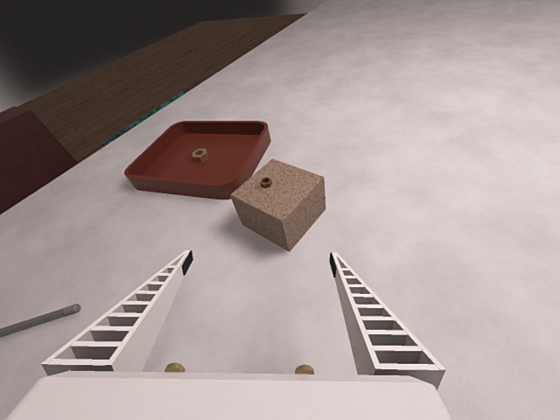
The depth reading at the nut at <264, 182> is 243 mm.
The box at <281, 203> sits 222 mm from the camera.
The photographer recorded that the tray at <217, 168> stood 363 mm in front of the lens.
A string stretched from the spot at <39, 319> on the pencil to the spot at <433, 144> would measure 458 mm.
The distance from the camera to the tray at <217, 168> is 363 mm.
